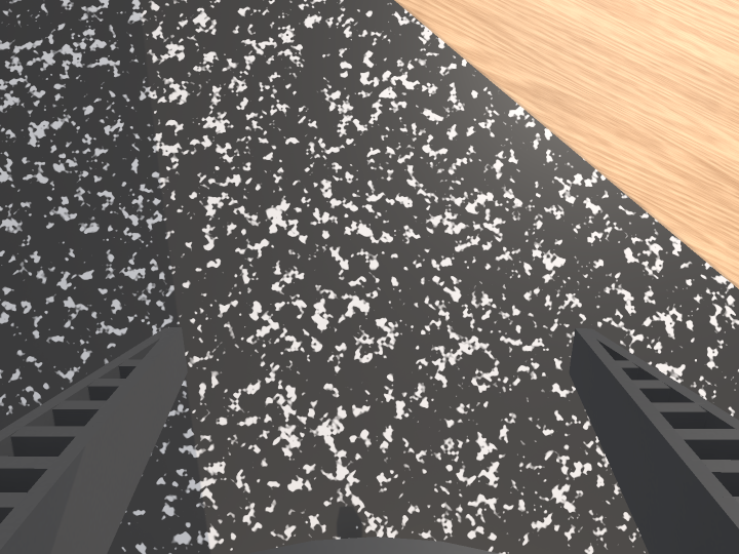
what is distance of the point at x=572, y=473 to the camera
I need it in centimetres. 27.1
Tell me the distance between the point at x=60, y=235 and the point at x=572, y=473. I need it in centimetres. 25.1
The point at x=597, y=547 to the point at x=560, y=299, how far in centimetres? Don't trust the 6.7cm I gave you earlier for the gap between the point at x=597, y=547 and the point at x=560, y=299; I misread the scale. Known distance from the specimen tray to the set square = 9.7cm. 10.8
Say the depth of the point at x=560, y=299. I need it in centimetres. 28.5
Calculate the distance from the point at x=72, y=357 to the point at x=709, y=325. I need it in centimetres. 28.7
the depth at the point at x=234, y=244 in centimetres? 28.2
